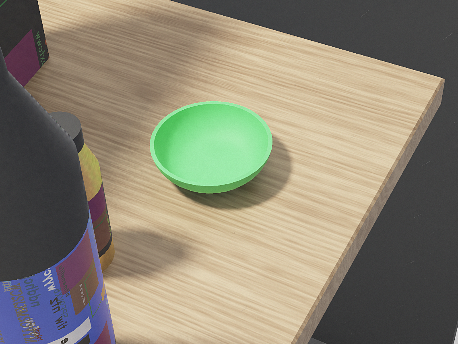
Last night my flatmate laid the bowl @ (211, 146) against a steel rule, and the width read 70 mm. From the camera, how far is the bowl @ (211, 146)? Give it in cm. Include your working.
Actual span ≈ 7.0 cm (your figure)
Edge pixels: (149, 147), (271, 147)
Apparent span = 271 - 149 = 122 px
Focal length ≈ 940 px
Distance from the camera = focal length * actual span / apparent span = 940 * 7.0 / 122 = 53.9 cm
